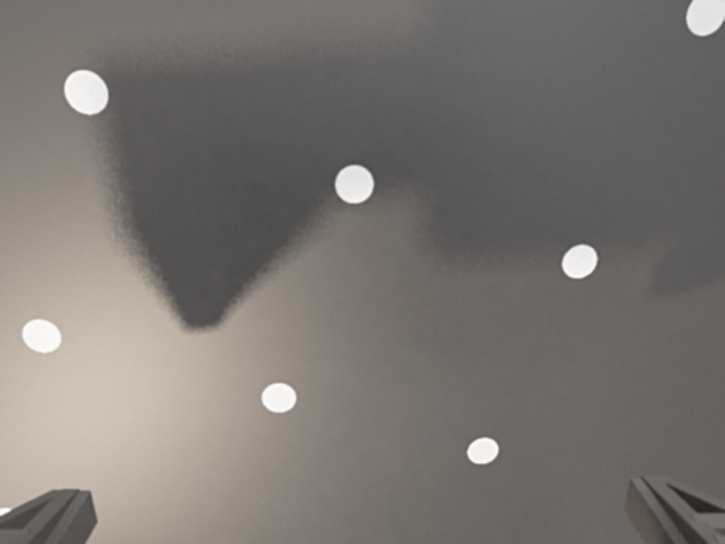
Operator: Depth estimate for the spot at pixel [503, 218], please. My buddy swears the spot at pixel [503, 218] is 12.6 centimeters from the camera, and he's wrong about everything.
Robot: That's 11.1 centimeters.
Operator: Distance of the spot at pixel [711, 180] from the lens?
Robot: It's 11.1 centimeters away.
